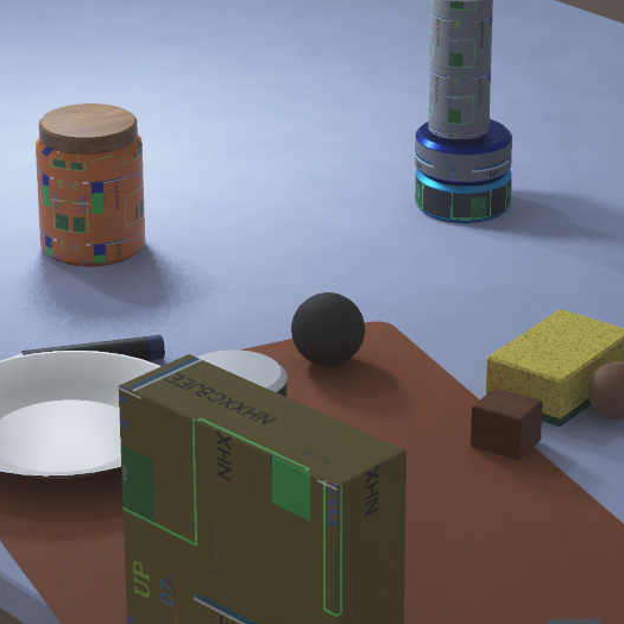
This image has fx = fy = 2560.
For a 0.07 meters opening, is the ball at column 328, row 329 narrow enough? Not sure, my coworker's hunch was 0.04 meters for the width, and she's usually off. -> yes
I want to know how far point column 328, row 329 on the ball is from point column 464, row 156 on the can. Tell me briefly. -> Straight line: 0.32 meters.
